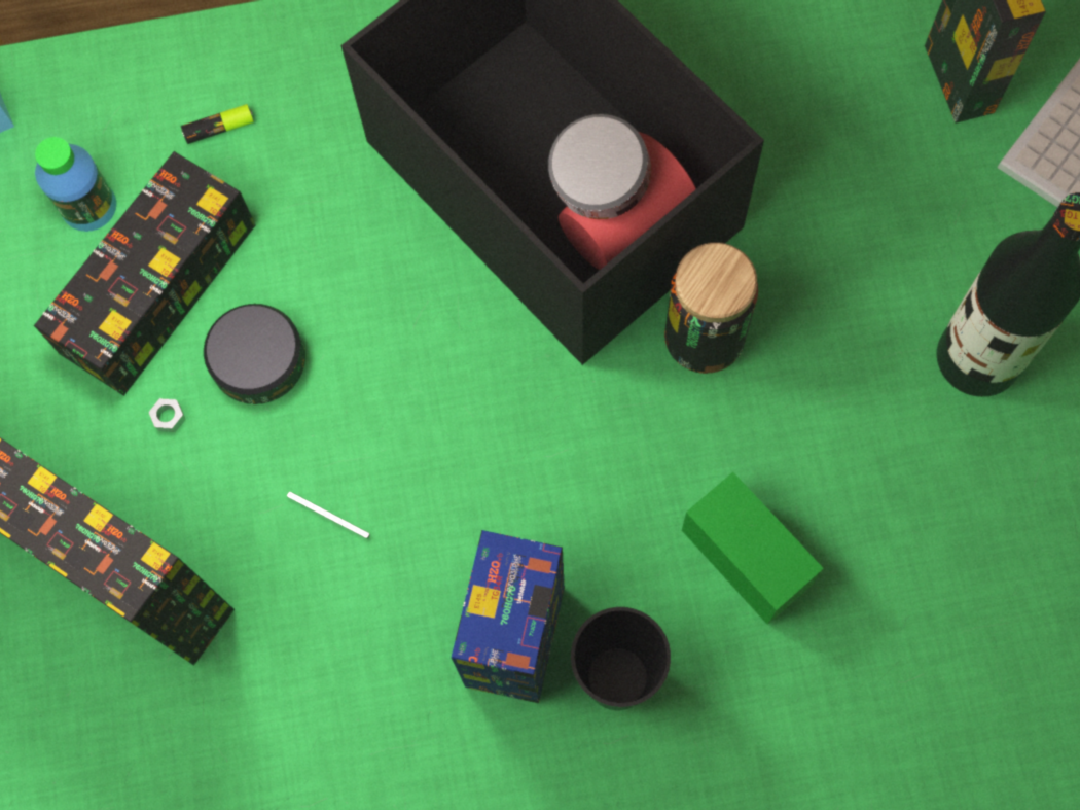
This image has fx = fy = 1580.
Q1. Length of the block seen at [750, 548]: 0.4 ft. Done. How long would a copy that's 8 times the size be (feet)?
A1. 3.2

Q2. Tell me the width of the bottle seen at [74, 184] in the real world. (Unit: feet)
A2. 0.2

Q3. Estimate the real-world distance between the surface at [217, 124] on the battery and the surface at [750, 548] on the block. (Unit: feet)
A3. 2.3

